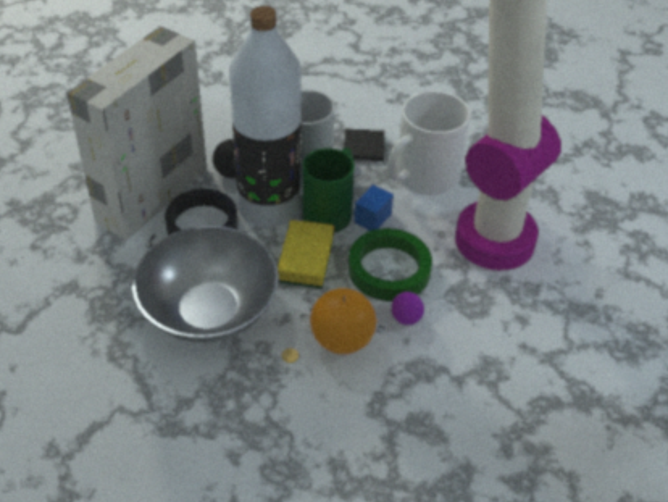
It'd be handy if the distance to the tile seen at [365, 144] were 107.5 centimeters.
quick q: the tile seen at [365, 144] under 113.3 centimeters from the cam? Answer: Nope.
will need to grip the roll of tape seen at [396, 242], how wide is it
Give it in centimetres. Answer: Approx. 10.3 centimeters.
